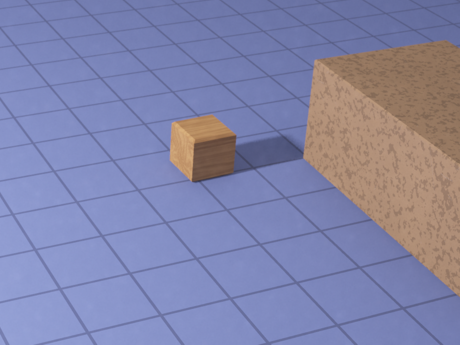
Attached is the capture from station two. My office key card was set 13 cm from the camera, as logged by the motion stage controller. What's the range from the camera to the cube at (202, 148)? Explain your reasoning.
True size ≈ 4.0 cm
Edge pixels: (170, 154), (235, 141)
Size in the image = sqrt((235 - 170)^2 + (154 - 141)^2) = 66 px
Focal length ≈ 1110 px
Depth = focal length * true size / size in the image = 1110 * 4.0 / 66 = 67.3 cm
